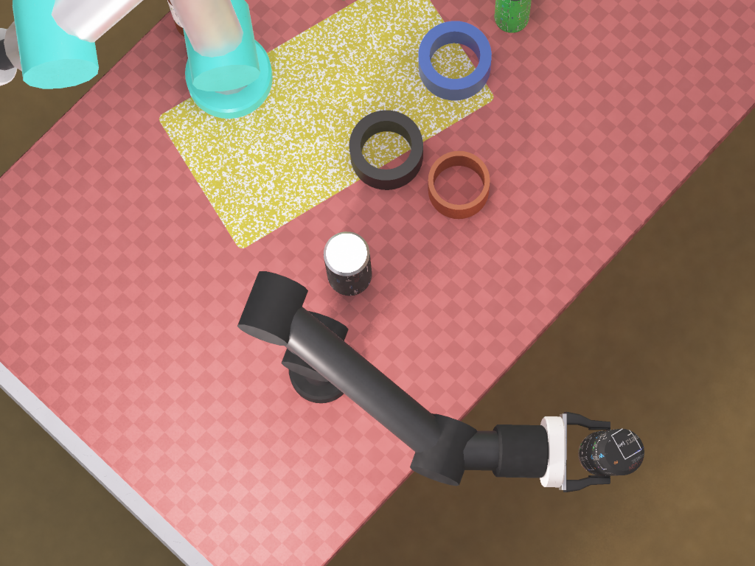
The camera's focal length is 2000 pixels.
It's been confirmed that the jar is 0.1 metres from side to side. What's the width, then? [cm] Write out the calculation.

Actual size ≈ 10.0 cm (your figure)
So the width is 10.0 cm.
